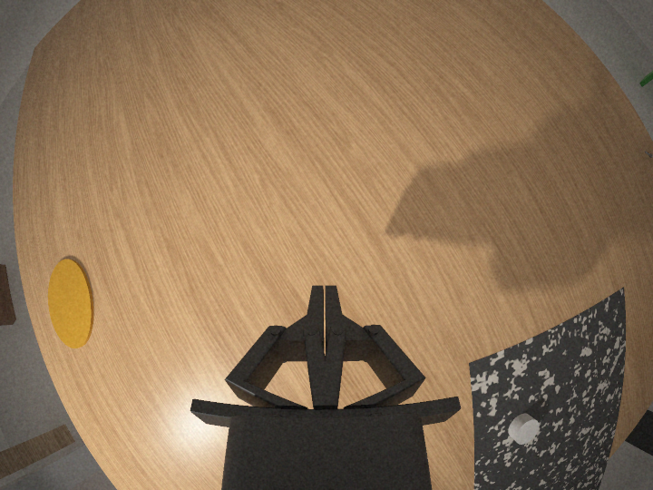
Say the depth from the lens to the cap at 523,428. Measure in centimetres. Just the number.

15.1

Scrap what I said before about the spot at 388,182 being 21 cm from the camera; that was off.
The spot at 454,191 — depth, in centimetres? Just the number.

19

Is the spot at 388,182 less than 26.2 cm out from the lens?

Yes.

